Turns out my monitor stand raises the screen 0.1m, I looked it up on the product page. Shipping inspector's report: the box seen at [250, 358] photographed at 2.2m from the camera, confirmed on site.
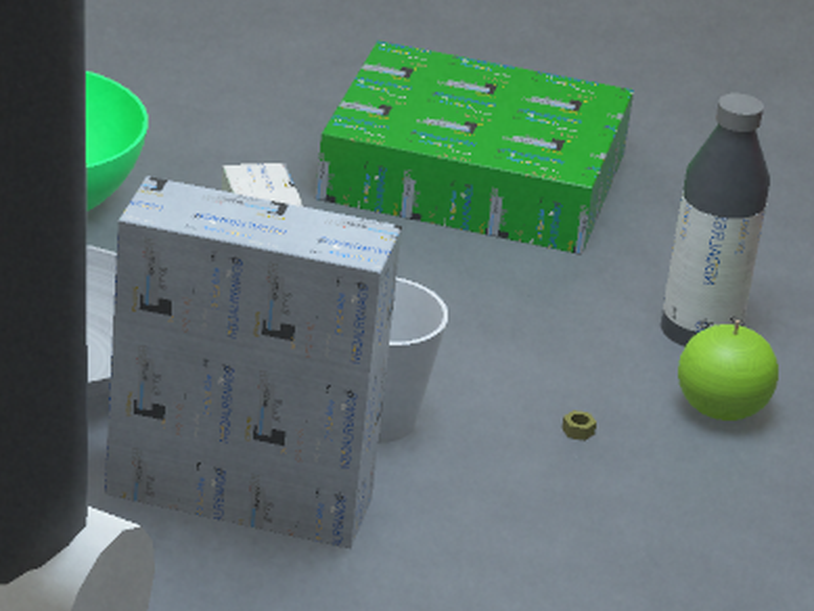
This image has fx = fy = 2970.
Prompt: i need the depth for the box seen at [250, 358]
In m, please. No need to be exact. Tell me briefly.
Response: Based on your figure, 2.2m.

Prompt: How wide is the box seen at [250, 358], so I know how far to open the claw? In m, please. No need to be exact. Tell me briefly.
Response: 0.2m wide.

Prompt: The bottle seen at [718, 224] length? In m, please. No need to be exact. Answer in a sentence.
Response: It's 0.2m long.

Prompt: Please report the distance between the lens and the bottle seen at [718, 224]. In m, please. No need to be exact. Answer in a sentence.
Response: That's 2.5m.

